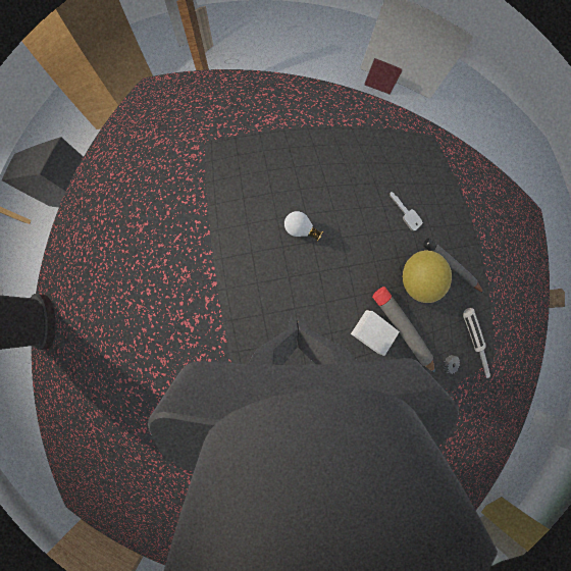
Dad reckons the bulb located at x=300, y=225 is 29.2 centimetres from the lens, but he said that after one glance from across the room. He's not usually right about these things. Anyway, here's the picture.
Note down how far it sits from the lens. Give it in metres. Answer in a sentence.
In camera coordinates, the bulb located at x=300, y=225 has a depth of 0.212 m.
